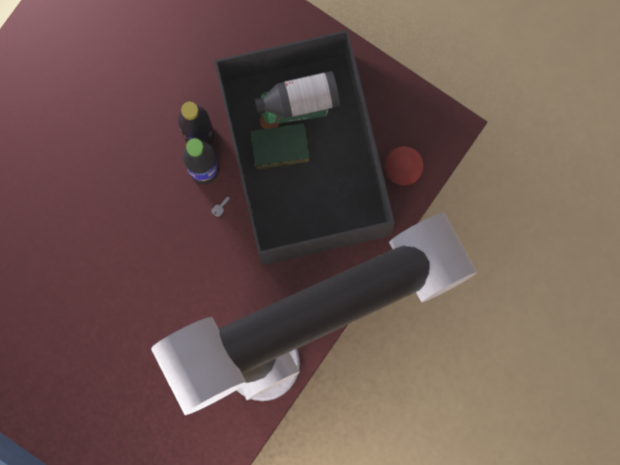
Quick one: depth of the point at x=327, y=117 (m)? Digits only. 3.3
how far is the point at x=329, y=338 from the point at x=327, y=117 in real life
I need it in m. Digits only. 0.44
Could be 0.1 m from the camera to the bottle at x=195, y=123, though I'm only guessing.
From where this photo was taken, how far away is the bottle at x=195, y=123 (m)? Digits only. 3.12
